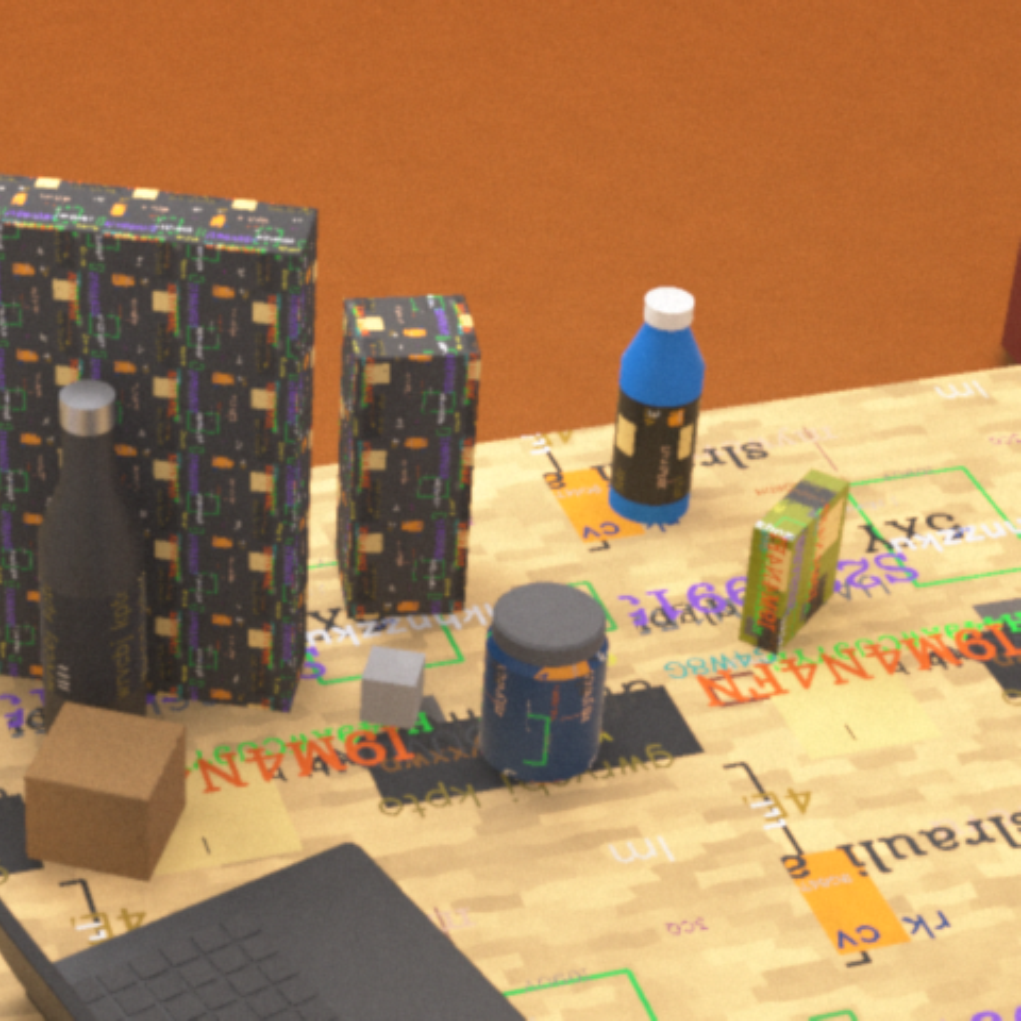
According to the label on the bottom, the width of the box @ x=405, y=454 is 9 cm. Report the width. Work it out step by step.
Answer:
True span = 9.0 cm (as stated)
So the width is 9.0 cm.
